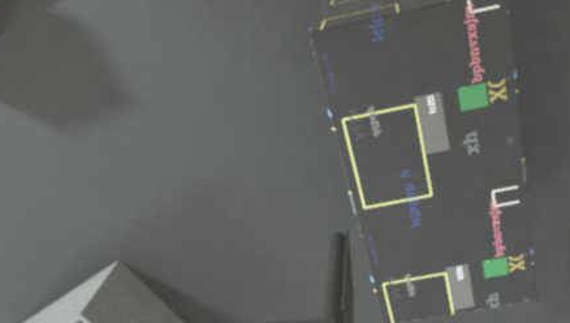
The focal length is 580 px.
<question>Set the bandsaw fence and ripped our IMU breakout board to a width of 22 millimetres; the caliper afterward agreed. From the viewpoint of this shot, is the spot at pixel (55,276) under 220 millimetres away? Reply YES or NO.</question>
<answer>NO.</answer>
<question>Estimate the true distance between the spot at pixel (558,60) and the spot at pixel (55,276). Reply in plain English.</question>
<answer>As the crow flies, the spot at pixel (558,60) to the spot at pixel (55,276) is 296 millimetres.</answer>
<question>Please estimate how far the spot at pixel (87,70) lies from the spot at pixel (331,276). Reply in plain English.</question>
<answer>Measured point to point, the spot at pixel (87,70) and the spot at pixel (331,276) are 202 millimetres apart.</answer>
